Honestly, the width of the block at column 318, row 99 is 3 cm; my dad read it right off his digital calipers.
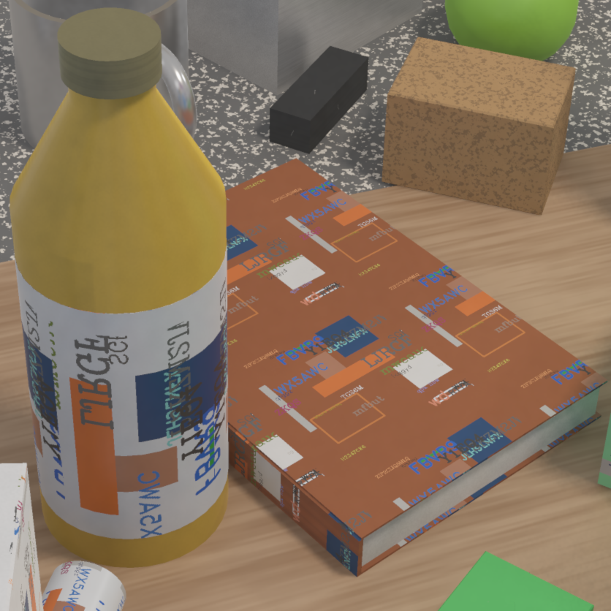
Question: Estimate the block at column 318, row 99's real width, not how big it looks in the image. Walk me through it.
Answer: True size ≈ 3.0 cm (your figure)
So the width is 3.0 cm.
